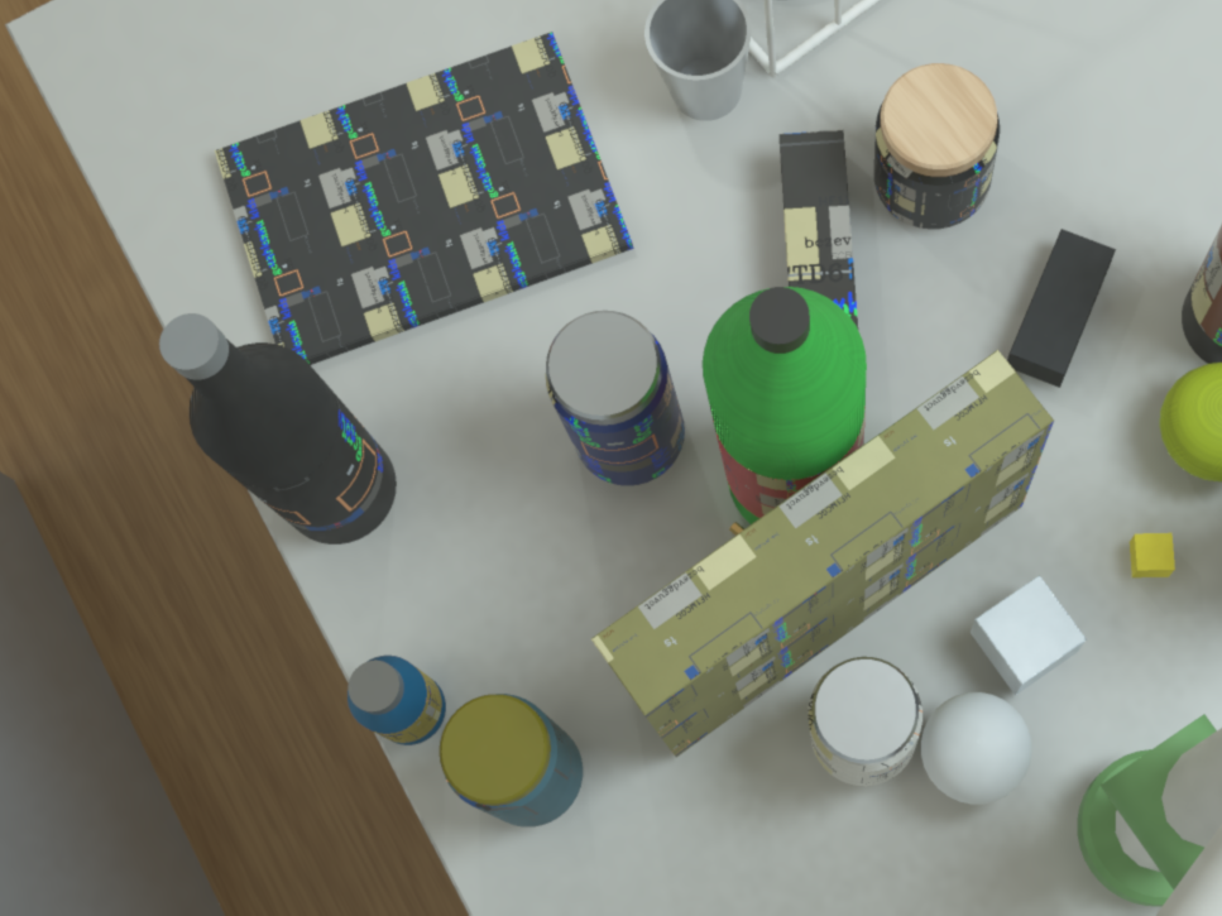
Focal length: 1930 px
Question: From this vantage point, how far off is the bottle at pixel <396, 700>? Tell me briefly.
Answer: Somewhere near 1126 mm.

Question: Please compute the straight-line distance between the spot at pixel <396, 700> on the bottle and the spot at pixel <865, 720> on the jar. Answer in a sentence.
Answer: My estimate is 274 mm.

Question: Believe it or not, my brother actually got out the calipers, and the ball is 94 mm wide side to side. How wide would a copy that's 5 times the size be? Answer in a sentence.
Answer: Going by the figure you gave, it's 470 mm.

